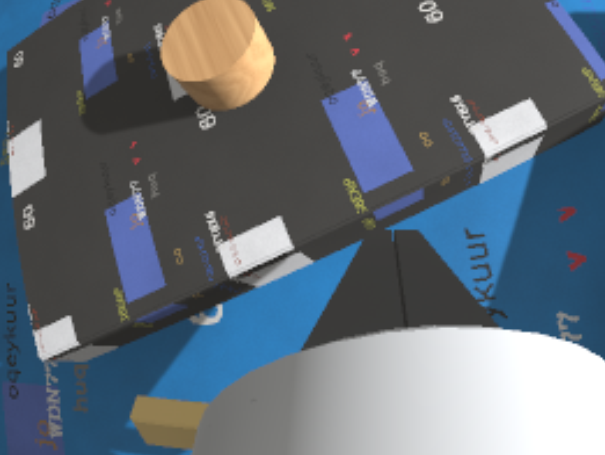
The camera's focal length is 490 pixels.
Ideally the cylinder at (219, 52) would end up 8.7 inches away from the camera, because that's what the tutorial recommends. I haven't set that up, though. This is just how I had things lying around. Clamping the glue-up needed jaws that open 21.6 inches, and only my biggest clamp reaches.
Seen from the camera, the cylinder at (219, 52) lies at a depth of 5.7 inches.
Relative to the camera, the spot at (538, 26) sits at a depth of 5.5 inches.
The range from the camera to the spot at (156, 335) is 7.1 inches.
